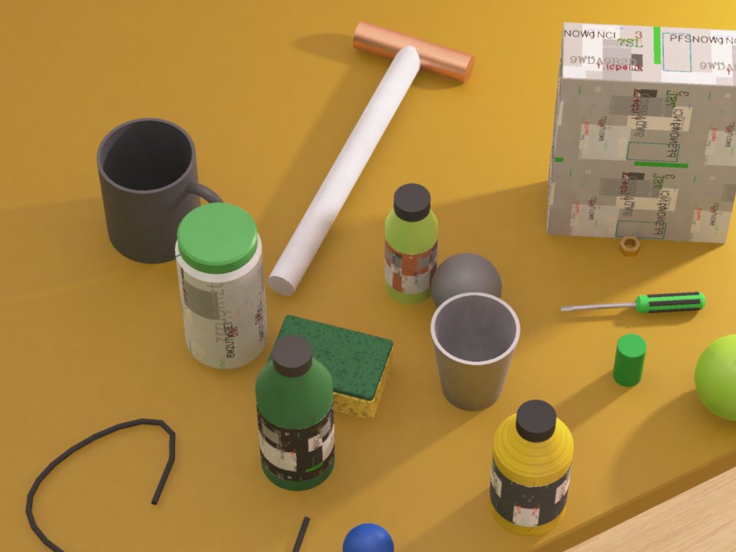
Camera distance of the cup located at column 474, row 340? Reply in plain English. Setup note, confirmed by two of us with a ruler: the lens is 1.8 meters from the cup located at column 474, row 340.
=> From what you told me, 1.8 meters.
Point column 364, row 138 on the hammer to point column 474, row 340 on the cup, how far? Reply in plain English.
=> It comes to 0.24 meters.
